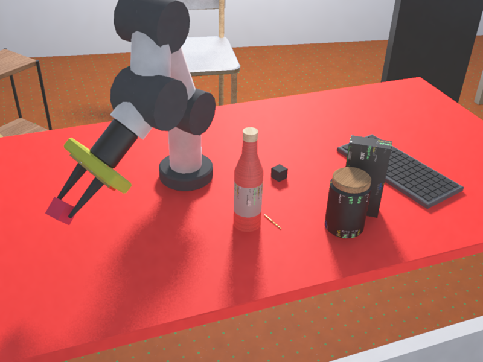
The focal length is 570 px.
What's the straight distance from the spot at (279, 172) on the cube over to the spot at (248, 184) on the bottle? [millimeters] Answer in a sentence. Between the spot at (279, 172) on the cube and the spot at (248, 184) on the bottle, the distance is 226 mm.
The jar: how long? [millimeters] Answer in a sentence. The span of the jar along its longest direction is 150 mm.
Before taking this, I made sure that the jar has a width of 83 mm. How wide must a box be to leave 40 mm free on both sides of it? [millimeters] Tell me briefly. It works out to 163 mm.
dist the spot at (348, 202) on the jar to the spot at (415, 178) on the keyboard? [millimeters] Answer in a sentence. Measured in 3D, the distance from the spot at (348, 202) on the jar to the spot at (415, 178) on the keyboard is 308 mm.
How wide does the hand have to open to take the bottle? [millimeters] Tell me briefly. Edge to edge, the bottle spans 58 mm.
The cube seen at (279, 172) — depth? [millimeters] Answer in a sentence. Measured from the camera, the cube seen at (279, 172) is 1357 mm away.
